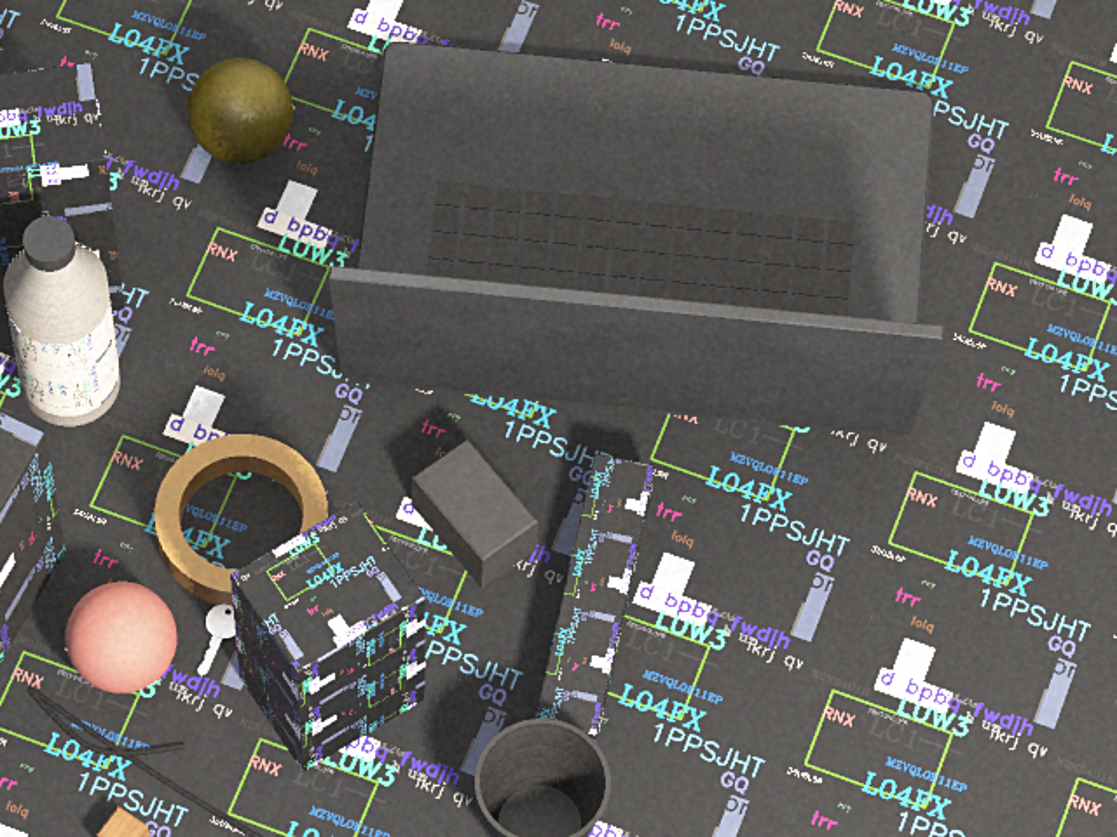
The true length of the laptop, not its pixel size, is 1.1 ft.
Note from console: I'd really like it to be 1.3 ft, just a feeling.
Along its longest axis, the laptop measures 1.1 ft.
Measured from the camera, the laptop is 9.7 ft away.
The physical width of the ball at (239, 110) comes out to 0.2 ft.
